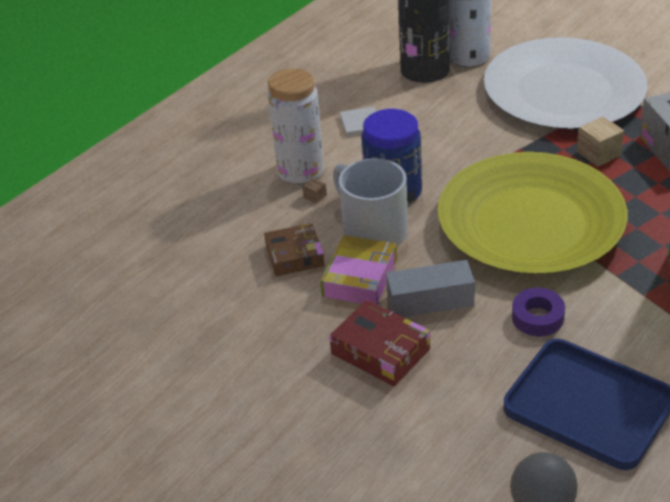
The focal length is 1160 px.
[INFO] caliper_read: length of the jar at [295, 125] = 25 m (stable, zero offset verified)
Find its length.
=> Roughly 0.16 m. The 25 m figure must have the wrong number or unit.
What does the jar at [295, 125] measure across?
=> 0.06 m
